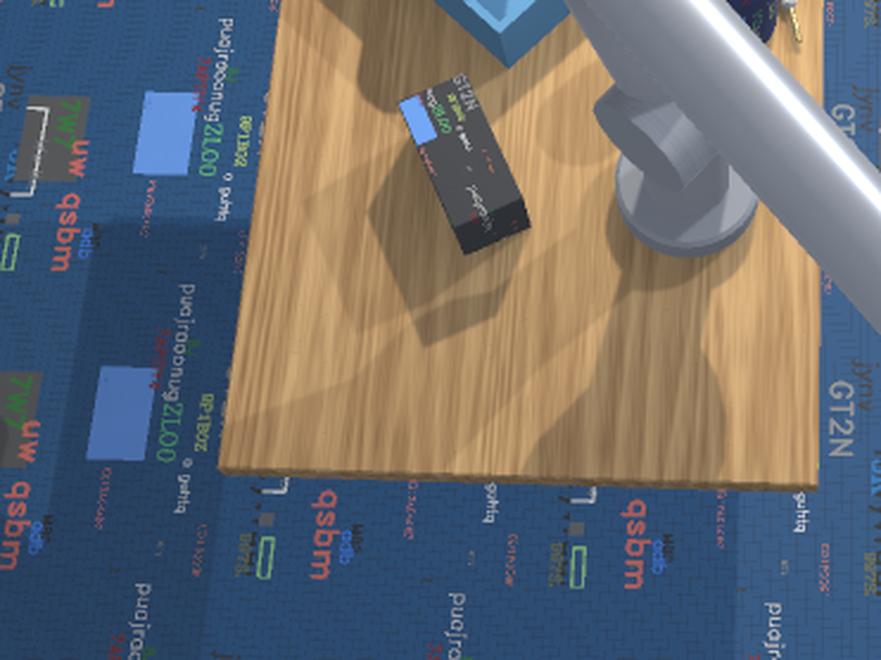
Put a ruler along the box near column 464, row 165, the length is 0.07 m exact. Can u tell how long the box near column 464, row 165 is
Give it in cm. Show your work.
Actual size ≈ 7.0 cm (your figure)
Answer: 7.0 cm
